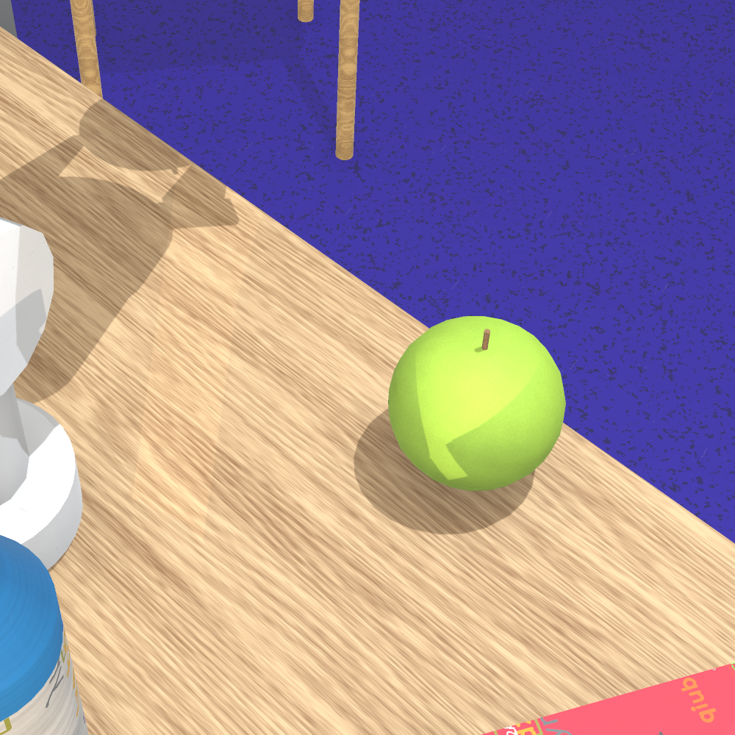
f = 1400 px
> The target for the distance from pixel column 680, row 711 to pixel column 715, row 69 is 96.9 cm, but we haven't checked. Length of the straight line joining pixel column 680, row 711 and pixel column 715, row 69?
The straight-line distance between pixel column 680, row 711 and pixel column 715, row 69 is 205.8 cm.
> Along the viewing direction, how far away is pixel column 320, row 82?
Relative to the camera, pixel column 320, row 82 sits at a depth of 234.7 cm.
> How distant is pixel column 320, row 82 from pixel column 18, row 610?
The distance from pixel column 18, row 610 to pixel column 320, row 82 is 200 cm.
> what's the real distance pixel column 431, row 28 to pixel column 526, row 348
The straight-line distance between pixel column 431, row 28 and pixel column 526, row 348 is 197.2 cm.
